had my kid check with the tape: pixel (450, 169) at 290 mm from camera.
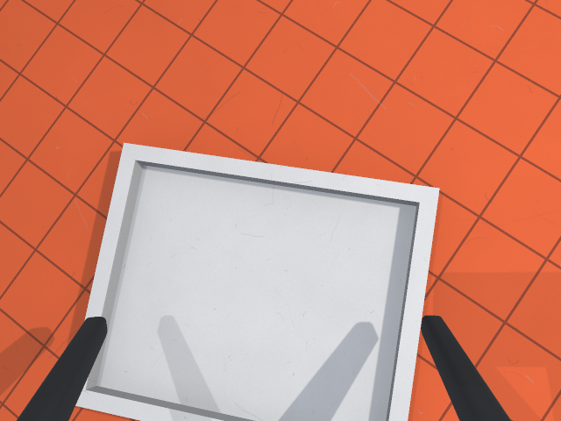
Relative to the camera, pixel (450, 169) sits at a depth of 290 mm.
